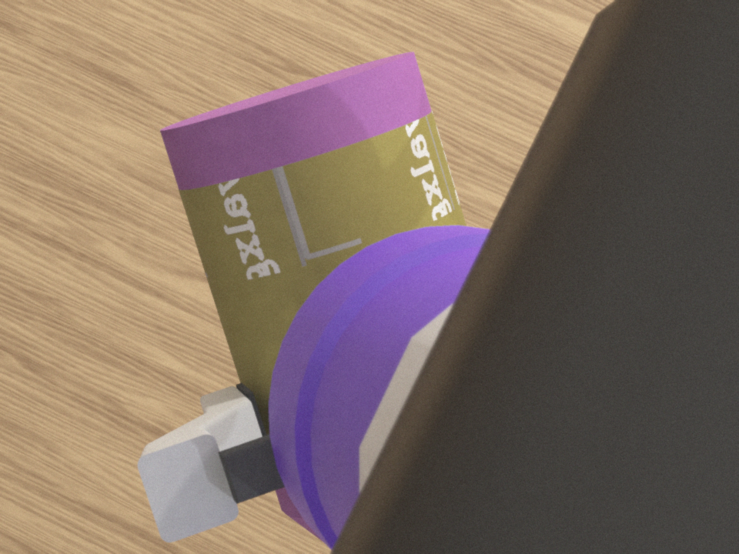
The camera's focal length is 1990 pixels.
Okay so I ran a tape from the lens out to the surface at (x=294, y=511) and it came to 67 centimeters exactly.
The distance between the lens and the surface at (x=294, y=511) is 67 centimeters.
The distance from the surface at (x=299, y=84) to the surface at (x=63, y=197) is 119.3 centimeters.
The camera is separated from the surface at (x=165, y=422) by 181.8 centimeters.
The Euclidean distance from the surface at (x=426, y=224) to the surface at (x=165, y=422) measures 119.7 centimeters.
